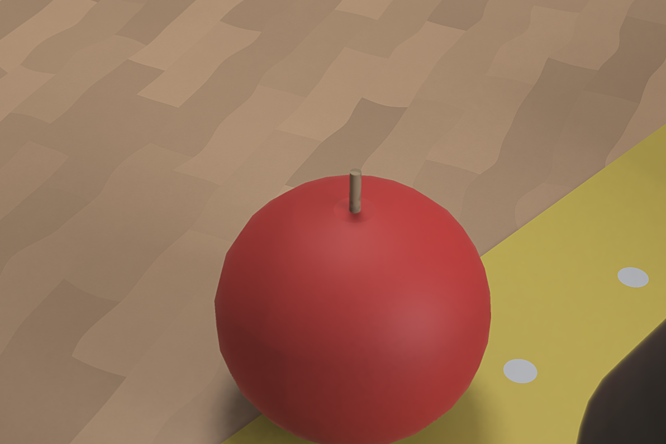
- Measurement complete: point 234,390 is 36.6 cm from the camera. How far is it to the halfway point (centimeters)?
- That would be 18.3 centimeters.
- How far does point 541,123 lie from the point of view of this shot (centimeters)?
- That's 48.6 centimeters.
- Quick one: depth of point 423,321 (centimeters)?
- The camera is 30.5 centimeters from point 423,321.
